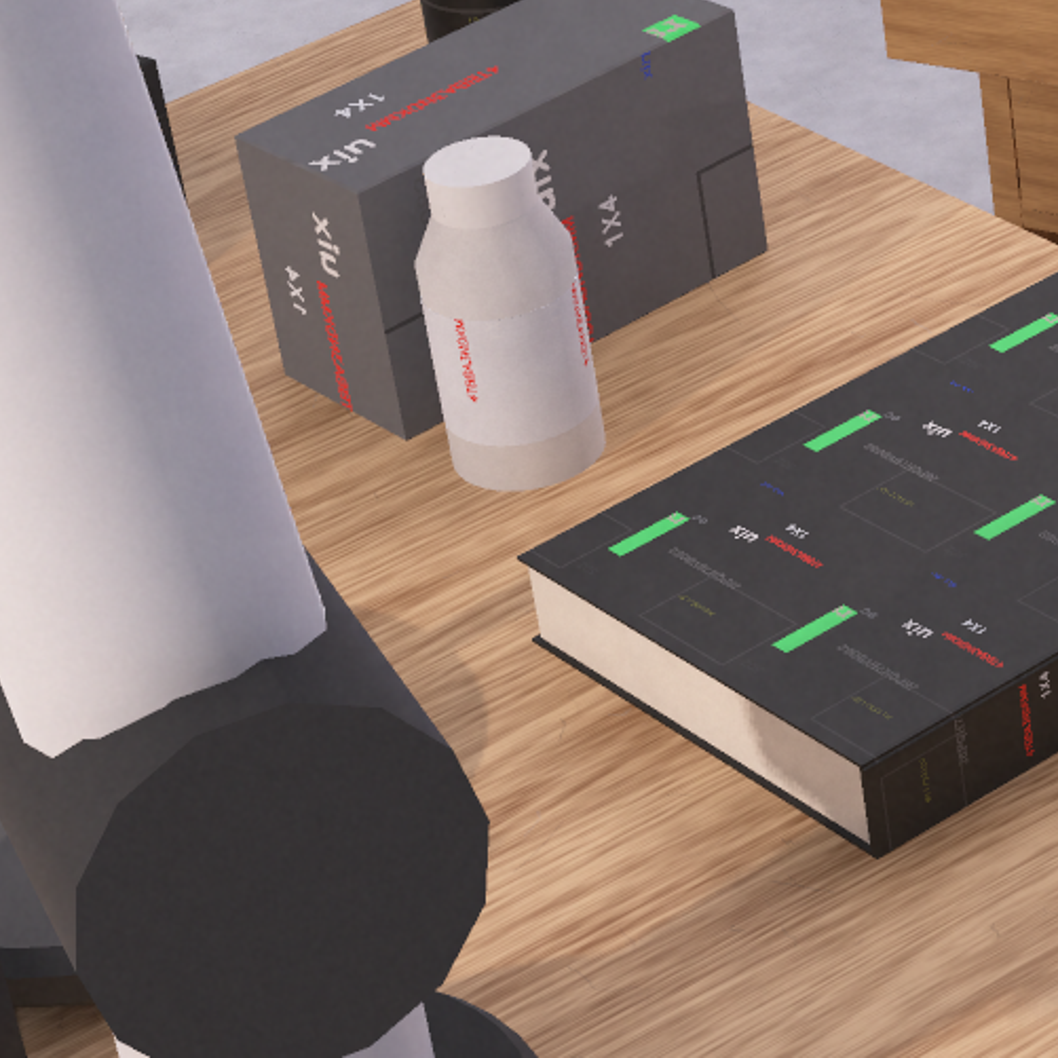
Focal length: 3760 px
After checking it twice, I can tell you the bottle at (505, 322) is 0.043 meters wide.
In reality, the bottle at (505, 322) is 0.043 meters wide.
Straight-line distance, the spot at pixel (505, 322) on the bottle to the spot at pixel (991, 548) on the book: 0.157 meters.
